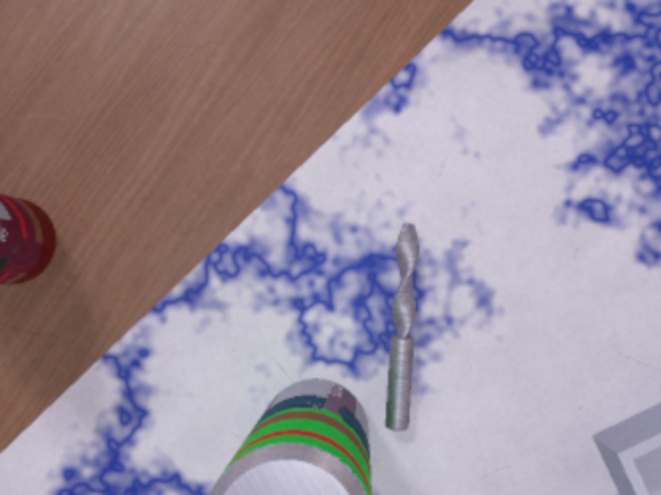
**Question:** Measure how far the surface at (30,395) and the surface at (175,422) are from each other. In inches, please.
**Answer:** 2.9

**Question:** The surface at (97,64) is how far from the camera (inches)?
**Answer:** 13.8

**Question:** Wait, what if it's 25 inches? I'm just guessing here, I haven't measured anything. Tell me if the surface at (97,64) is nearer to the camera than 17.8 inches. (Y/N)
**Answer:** Y

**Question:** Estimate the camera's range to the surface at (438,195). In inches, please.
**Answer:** 13.4

